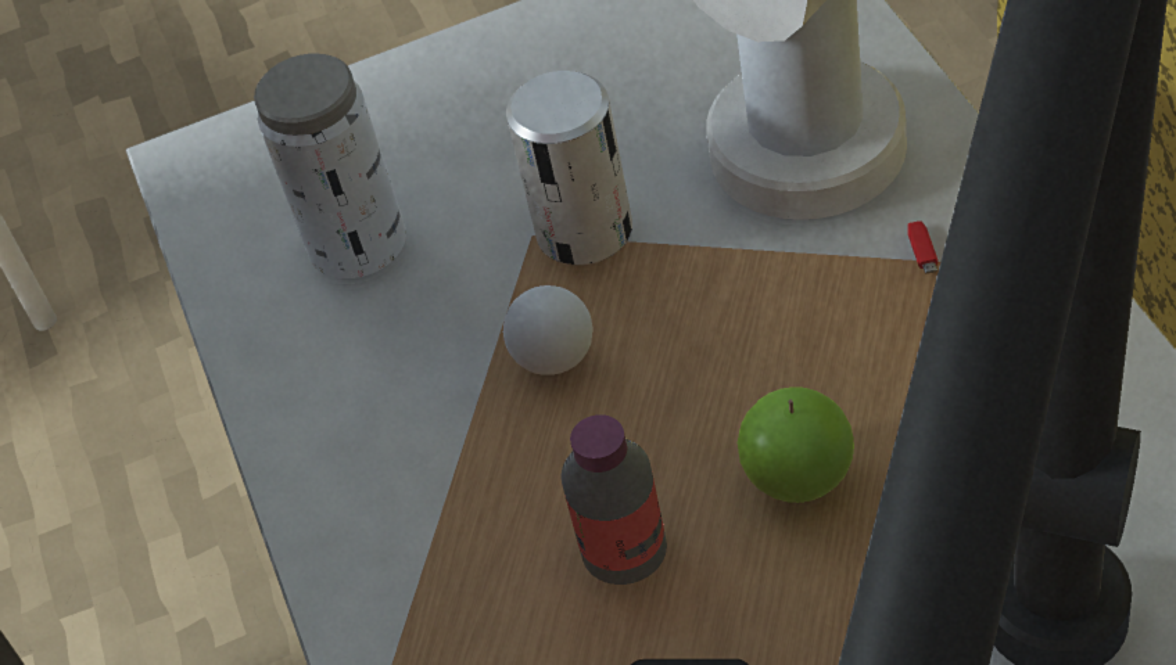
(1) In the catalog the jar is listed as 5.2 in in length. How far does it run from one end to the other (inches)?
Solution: 5.2 in
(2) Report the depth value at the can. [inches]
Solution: roughly 41.2 in
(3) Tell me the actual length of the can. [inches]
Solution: roughly 4.4 in
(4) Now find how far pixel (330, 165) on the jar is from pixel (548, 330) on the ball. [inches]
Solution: roughly 6 in
